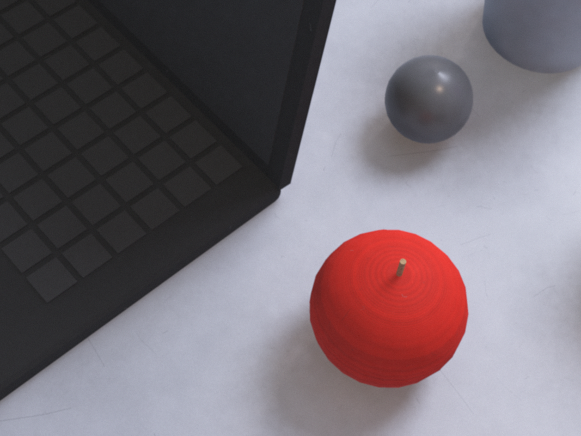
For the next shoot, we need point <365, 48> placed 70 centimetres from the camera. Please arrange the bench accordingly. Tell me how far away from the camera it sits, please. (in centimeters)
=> about 54.9 centimetres
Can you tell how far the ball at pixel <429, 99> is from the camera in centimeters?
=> about 48.6 centimetres
